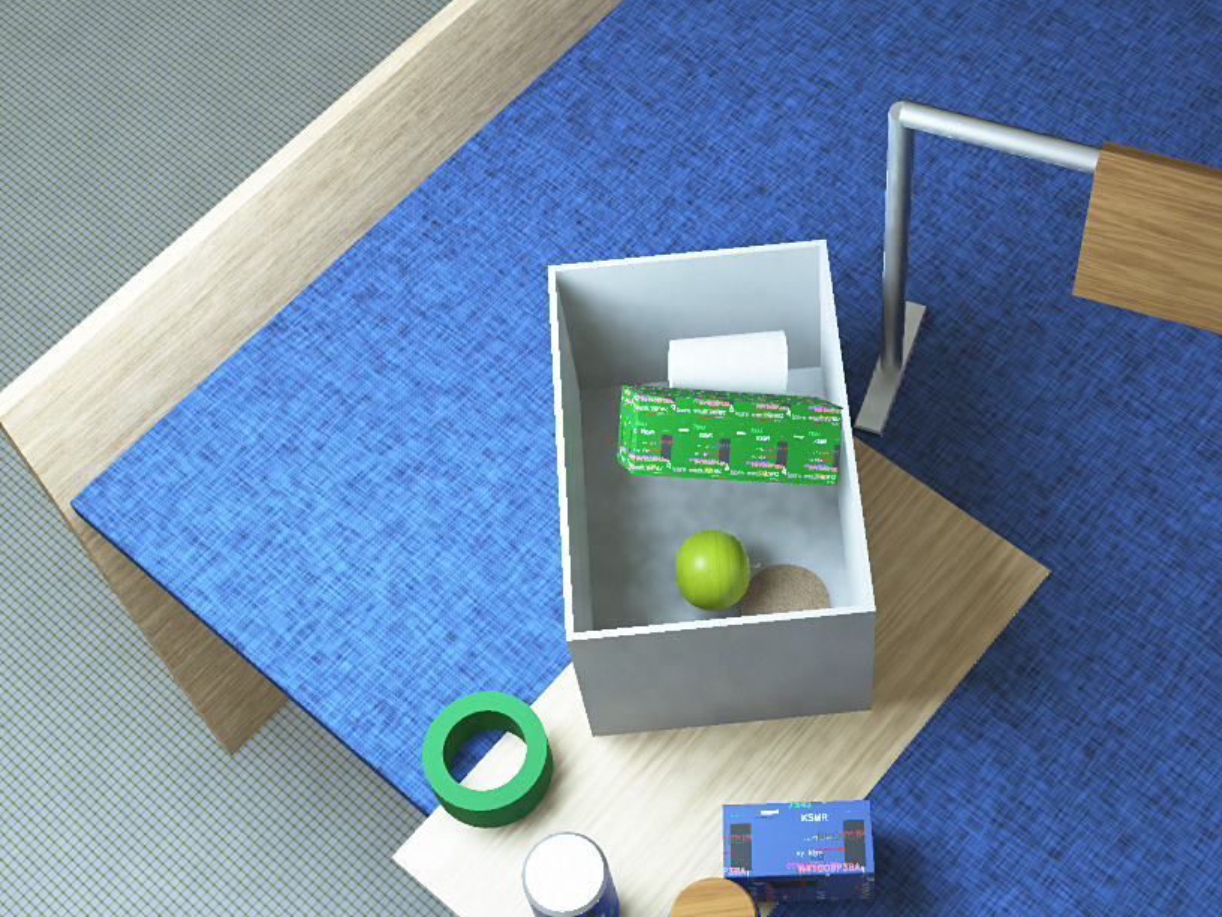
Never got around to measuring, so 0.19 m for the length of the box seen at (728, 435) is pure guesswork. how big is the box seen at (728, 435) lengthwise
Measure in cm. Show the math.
Distance: about 183.9 cm
Edge pixels: (618, 429), (838, 443)
Span in pixels = sqrt((838 - 618)^2 + (443 - 429)^2) = 220 px
Focal length: about 2070 px
Actual span = distance * span in pixels / focal length = 183.9 * 220 / 2070 = 19.5 cm
